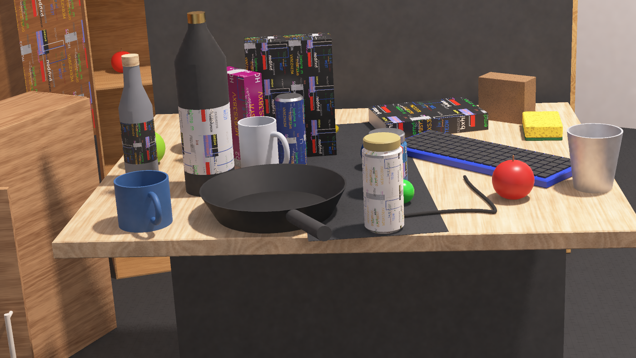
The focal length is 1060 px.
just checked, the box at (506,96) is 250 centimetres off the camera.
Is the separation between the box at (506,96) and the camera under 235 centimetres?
No.

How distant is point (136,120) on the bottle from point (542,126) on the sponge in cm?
89

